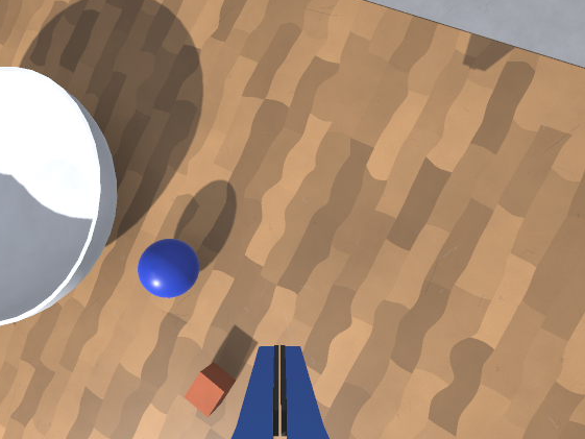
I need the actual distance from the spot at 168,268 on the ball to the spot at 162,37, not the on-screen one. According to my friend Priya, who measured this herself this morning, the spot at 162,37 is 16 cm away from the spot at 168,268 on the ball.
16 cm.
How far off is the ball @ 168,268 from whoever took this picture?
19.7 cm.
